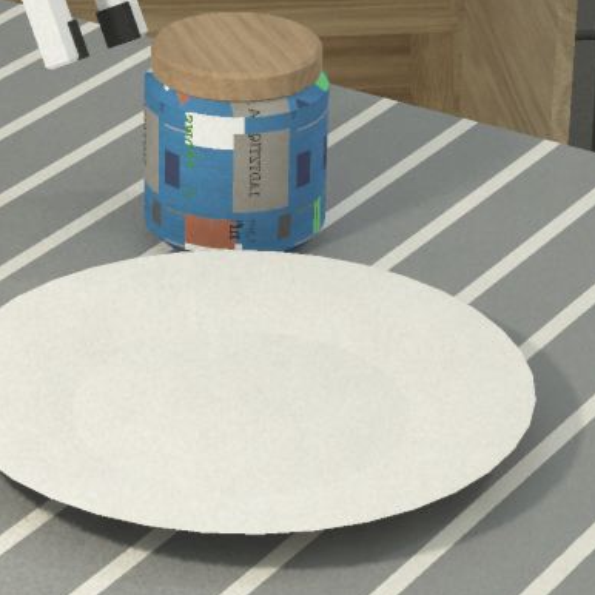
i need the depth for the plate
1.32m

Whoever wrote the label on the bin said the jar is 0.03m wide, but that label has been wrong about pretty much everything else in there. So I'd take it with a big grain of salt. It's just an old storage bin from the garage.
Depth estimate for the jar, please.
1.41m

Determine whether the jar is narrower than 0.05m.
No

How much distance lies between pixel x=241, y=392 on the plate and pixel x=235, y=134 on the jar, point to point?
0.15m

